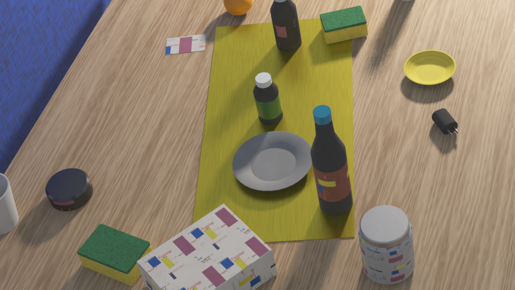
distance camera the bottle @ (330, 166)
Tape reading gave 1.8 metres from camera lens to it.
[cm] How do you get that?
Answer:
Distance = 180.0 cm (your figure)
Answer: 180.0 cm
